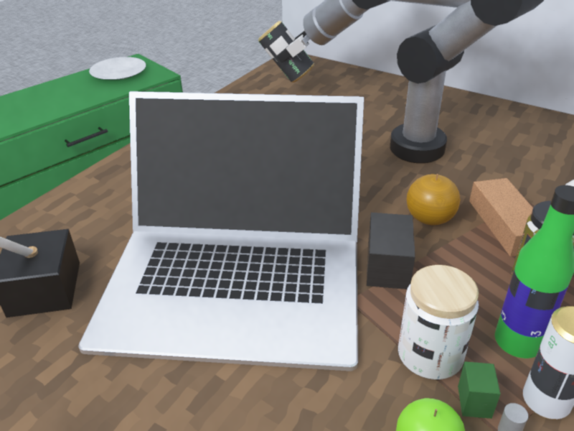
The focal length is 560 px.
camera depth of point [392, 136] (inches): 42.8
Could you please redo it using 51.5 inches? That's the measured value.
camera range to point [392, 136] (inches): 51.5
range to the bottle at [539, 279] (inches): 29.7
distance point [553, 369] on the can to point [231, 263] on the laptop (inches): 21.2
